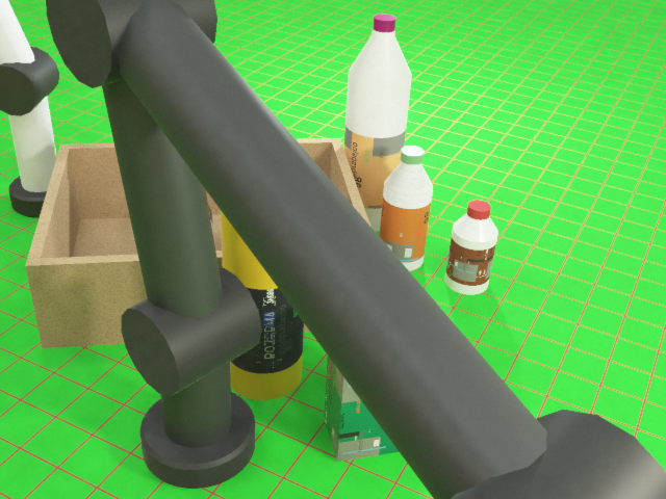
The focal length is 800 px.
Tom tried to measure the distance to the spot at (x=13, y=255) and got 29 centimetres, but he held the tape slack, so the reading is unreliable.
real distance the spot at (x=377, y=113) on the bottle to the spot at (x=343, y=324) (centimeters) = 70
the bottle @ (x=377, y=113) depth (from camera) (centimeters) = 109
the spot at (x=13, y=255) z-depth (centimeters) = 111
